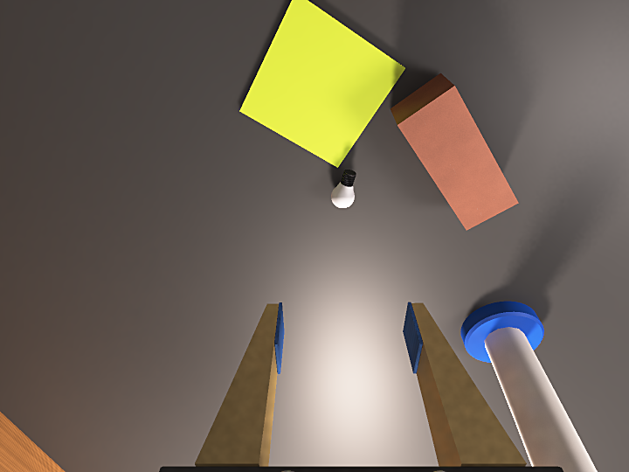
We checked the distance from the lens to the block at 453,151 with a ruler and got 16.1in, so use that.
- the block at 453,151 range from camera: 16.1in
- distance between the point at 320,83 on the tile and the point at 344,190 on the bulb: 5.1in
